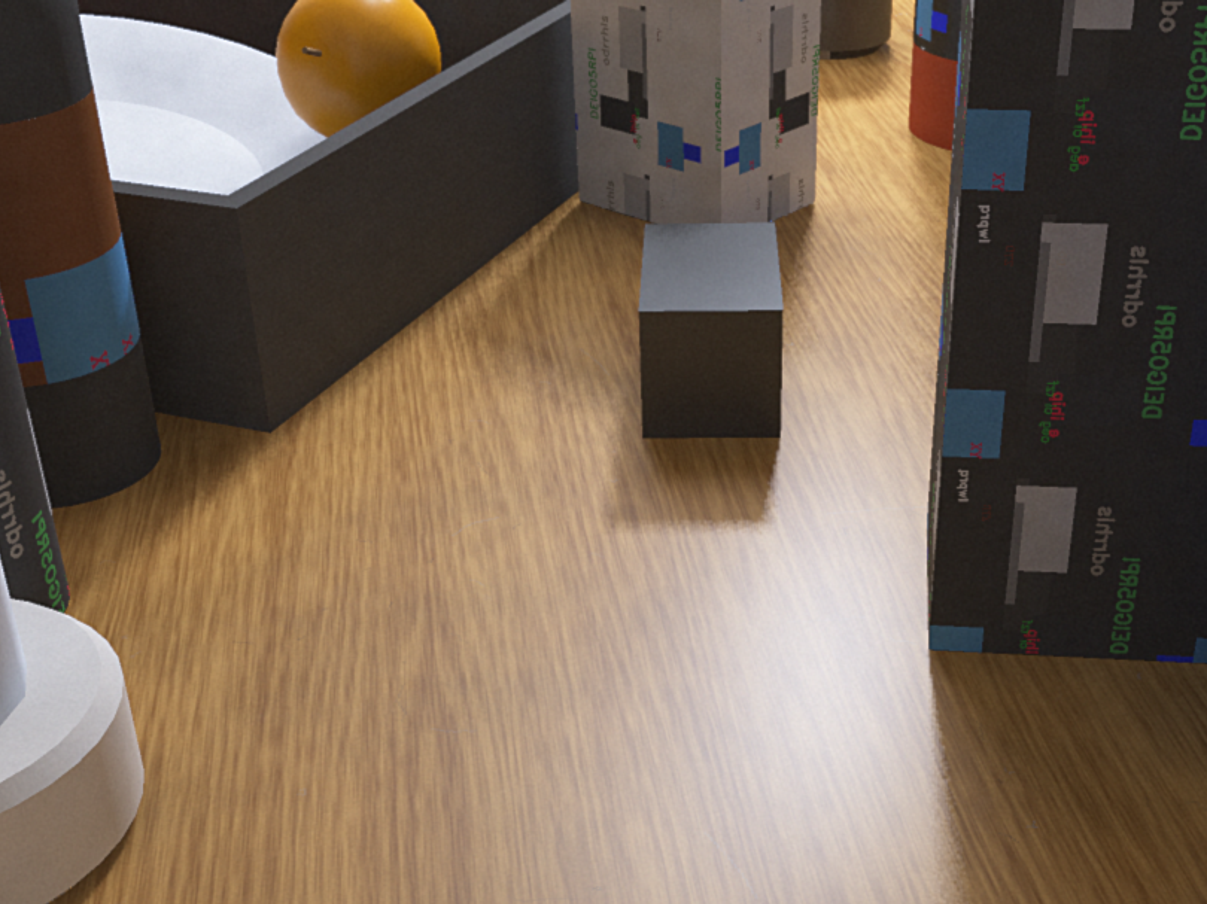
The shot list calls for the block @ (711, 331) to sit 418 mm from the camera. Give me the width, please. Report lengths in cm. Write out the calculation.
Distance ~ 54.6 cm
Edge pixels: (640, 330), (781, 330)
Apparent span = 781 - 640 = 141 px
Focal length ~ 1790 px
True span = distance * apparent span / focal length = 54.6 * 141 / 1790 = 4.3 cm
